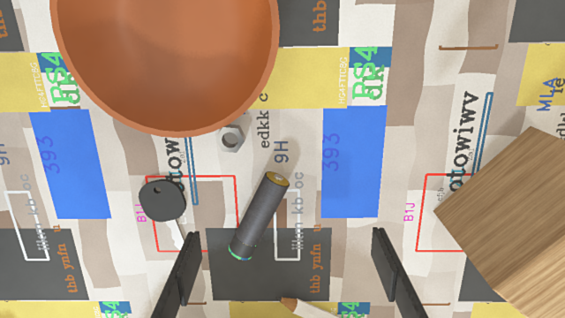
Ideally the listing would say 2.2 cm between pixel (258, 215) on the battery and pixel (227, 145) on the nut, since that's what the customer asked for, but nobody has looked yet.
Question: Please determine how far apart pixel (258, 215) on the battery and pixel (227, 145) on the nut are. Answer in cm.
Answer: ~4 centimetres

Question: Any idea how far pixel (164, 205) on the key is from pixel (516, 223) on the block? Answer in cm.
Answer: ~16.9 centimetres

